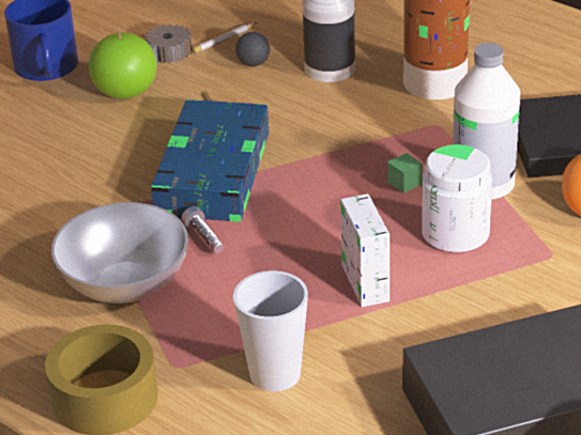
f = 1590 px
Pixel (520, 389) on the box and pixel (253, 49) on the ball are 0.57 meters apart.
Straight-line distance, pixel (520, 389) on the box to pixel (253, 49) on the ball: 0.57 meters.
